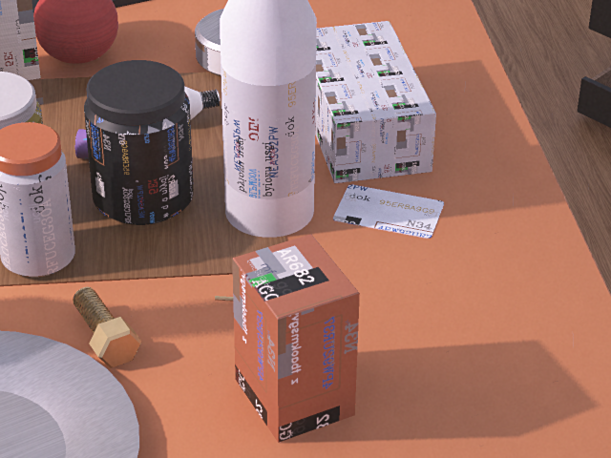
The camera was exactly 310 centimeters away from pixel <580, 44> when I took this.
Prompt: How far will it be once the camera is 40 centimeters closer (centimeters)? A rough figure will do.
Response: 270 centimeters

